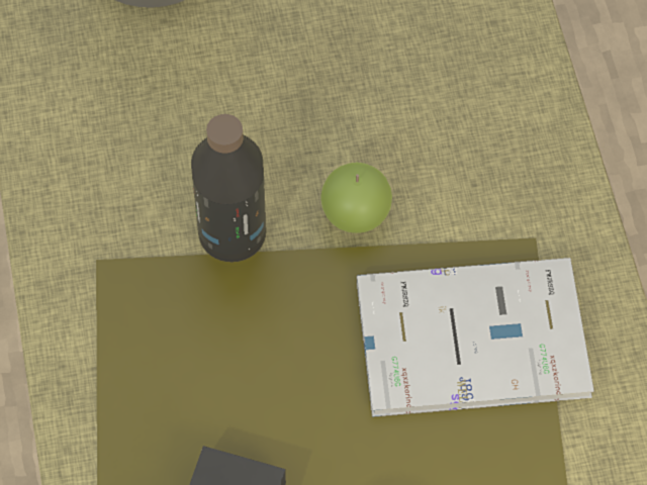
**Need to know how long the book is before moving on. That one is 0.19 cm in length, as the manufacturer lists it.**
0.19 cm can't be right. It looks like about 0.19 m.

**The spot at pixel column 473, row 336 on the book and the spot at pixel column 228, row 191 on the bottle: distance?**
The distance is about 0.25 m.

